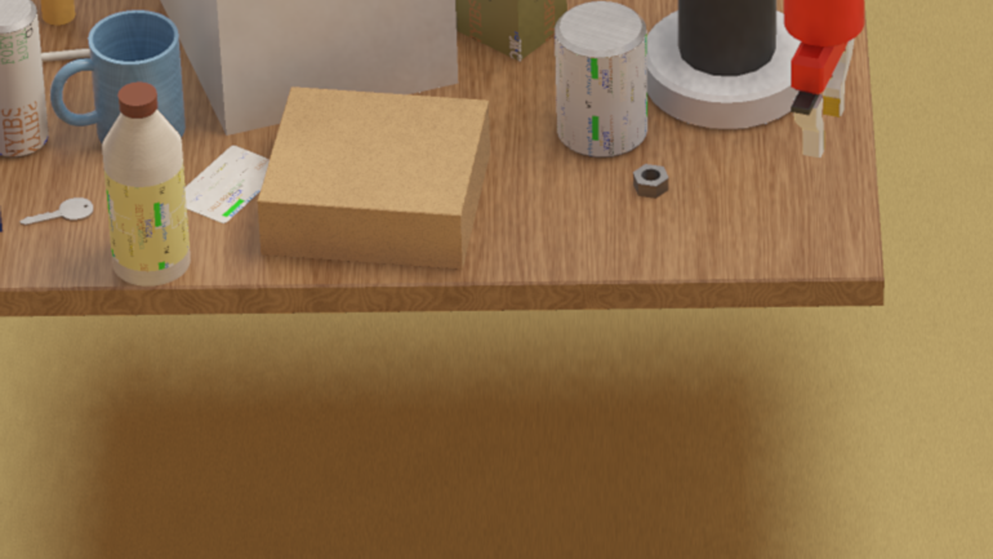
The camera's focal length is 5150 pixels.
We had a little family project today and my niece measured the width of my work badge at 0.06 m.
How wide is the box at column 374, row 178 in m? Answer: 0.17 m
